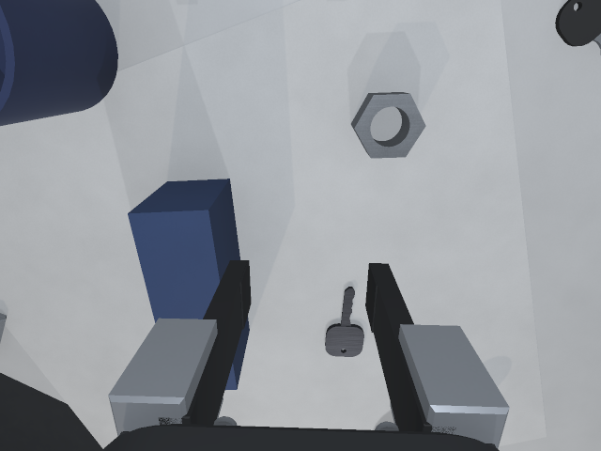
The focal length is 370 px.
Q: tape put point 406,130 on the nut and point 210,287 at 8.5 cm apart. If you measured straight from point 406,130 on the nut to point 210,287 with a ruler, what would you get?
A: 8.5 cm
